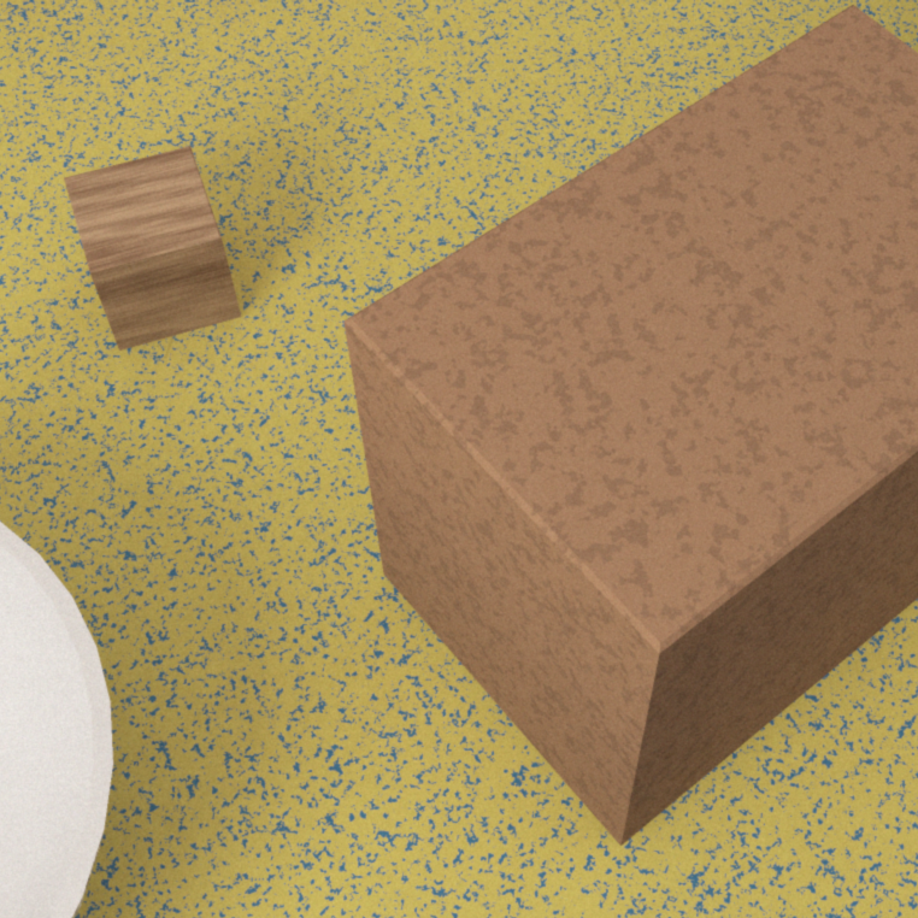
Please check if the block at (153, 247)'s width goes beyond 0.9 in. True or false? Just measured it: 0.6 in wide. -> False
